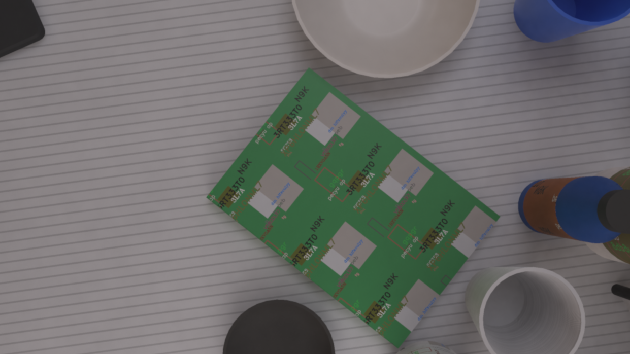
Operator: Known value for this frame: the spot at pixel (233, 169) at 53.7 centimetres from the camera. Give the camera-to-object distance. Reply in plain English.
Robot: The stated value is 53.7 centimetres.
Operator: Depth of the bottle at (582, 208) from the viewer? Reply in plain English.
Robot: 42.5 centimetres from the camera.
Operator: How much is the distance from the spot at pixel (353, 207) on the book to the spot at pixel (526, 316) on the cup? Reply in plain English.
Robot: Straight line: 18.4 centimetres.
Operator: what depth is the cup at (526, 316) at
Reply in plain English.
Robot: Depth: 52.7 centimetres.
